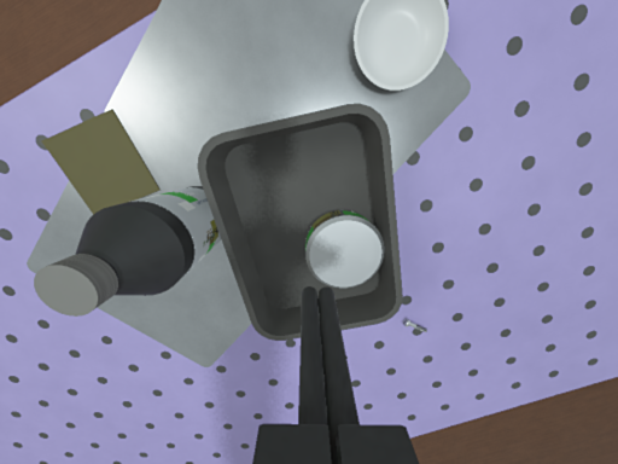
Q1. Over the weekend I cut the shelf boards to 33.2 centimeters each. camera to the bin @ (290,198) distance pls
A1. Around 24.7 centimeters.

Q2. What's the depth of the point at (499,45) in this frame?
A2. The point at (499,45) sits about 20.8 centimeters away.

